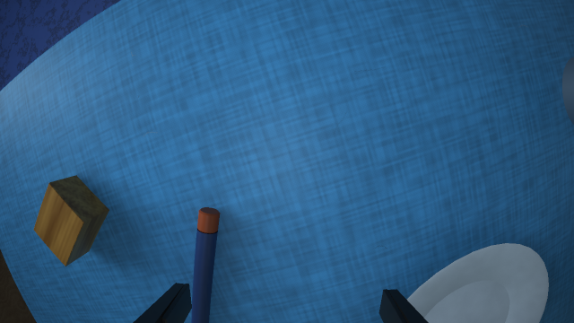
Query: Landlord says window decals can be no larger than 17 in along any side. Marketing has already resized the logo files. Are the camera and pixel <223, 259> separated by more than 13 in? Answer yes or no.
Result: No
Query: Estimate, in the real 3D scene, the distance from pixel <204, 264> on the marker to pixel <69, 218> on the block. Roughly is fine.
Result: ~4 in
